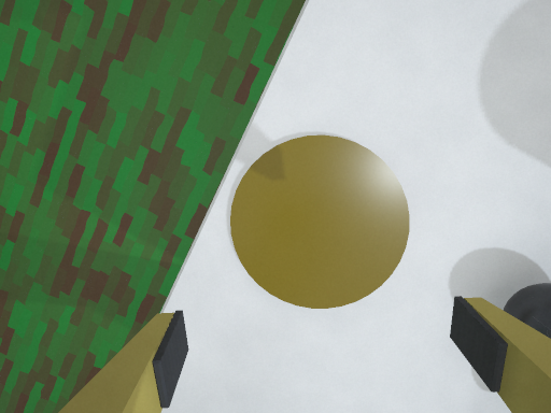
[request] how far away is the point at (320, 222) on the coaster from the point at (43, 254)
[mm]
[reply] ~1201 mm
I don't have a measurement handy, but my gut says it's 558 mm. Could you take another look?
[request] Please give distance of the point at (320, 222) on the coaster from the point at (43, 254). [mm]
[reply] ~1201 mm
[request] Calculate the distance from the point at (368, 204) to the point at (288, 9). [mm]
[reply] ~869 mm
